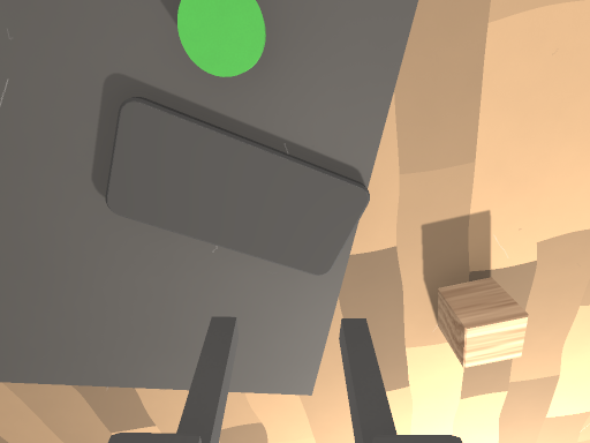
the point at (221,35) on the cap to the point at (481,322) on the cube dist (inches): 9.3
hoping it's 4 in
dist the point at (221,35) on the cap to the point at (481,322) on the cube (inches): 9.3
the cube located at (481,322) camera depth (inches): 8.5
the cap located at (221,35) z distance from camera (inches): 5.9
